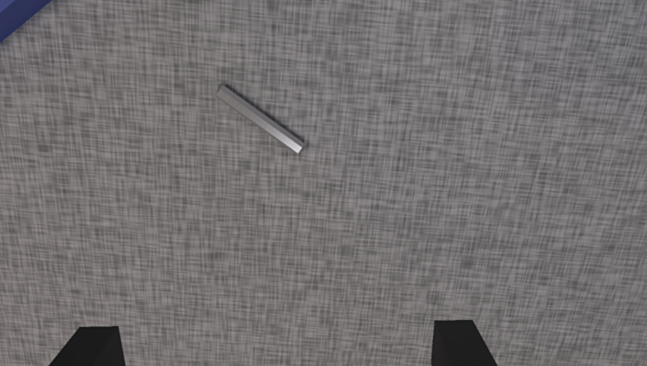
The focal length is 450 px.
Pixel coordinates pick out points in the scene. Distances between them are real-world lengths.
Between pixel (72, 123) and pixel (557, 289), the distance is 39 cm.
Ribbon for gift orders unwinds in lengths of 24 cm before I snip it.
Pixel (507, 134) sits 32 cm from the camera.
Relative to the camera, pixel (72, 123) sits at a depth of 32 cm.
